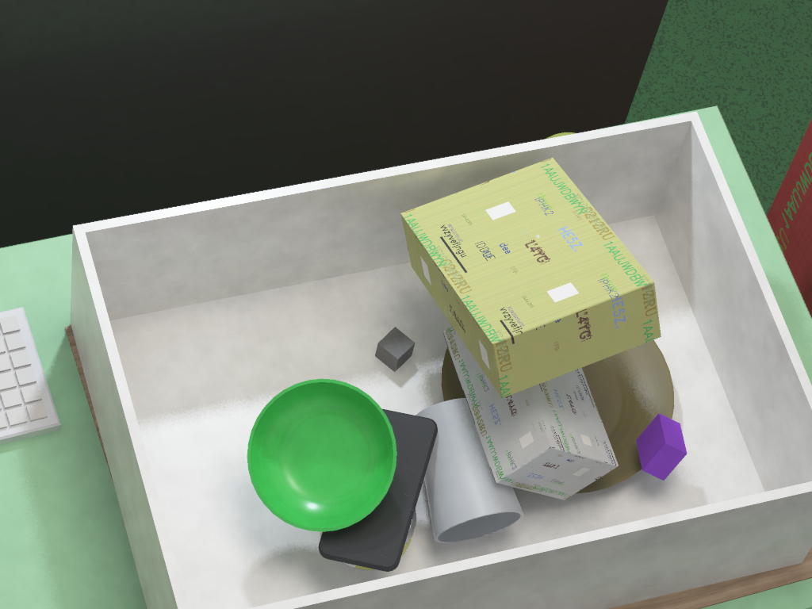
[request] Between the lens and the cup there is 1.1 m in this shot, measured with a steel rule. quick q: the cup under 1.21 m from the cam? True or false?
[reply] true
